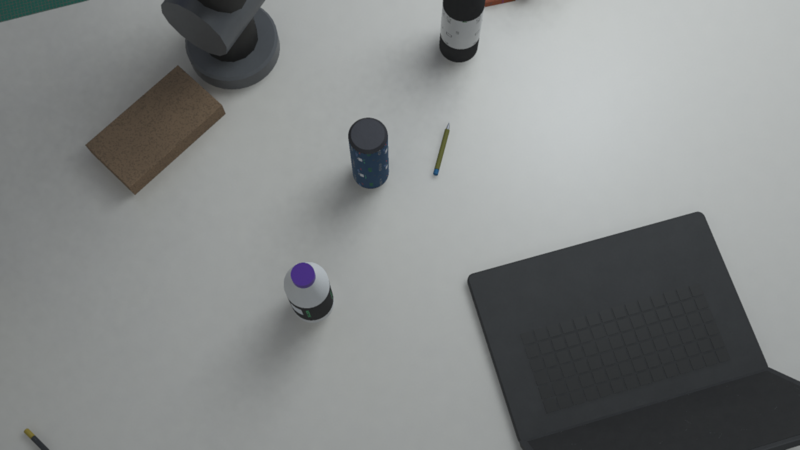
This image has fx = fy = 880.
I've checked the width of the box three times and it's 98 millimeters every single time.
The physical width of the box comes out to 98 millimeters.
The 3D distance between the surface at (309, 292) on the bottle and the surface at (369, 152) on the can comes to 189 millimeters.
